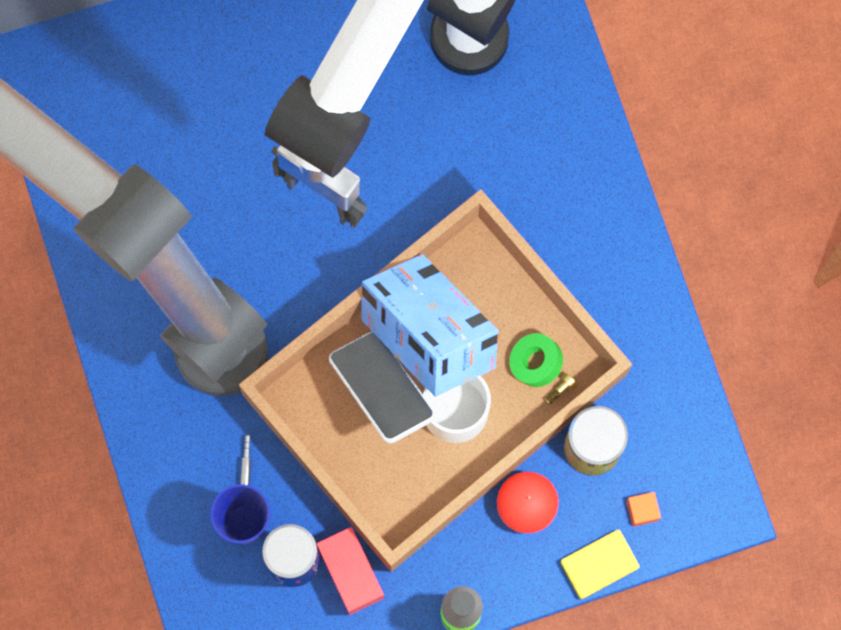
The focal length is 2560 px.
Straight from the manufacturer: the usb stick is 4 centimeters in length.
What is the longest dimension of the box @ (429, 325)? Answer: 18 centimeters.
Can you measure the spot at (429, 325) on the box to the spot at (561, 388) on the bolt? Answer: The distance is about 22 centimeters.
